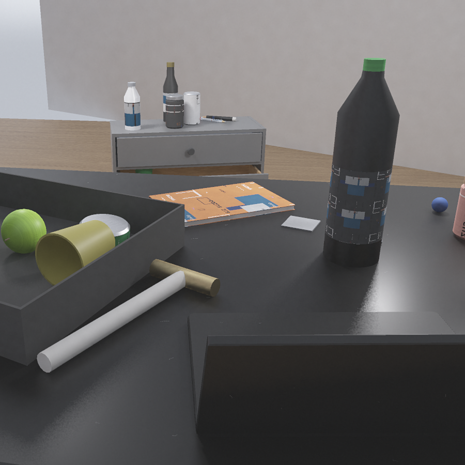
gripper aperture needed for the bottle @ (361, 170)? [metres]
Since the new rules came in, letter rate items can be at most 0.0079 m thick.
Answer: 0.086
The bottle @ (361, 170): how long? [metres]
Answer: 0.313
